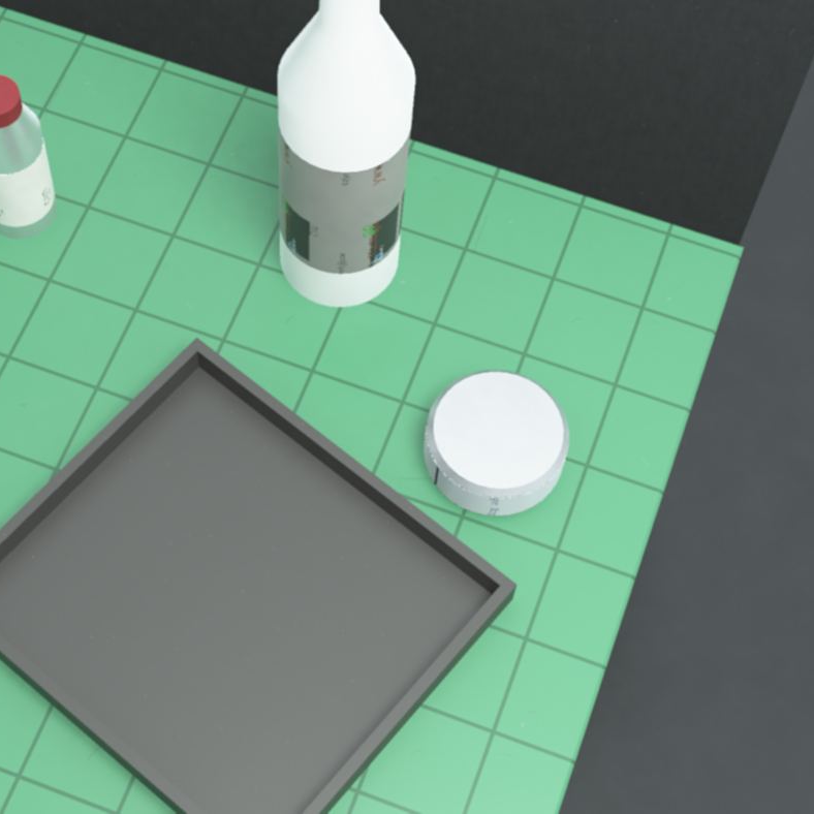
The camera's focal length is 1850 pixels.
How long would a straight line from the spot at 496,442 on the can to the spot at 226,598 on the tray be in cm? 18.3
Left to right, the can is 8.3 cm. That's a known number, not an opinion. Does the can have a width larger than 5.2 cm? Yes
